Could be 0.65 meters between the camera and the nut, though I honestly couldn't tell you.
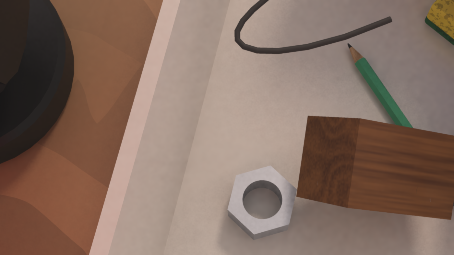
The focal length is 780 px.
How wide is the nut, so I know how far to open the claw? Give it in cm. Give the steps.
Depth ≈ 47.9 cm
Endpoints: (231, 195), (292, 210)
Apparent span = sqrt((292 - 231)^2 + (210 - 195)^2) = 63 px
Real span = depth * apparent span / focal length = 47.9 * 63 / 780 = 3.9 cm
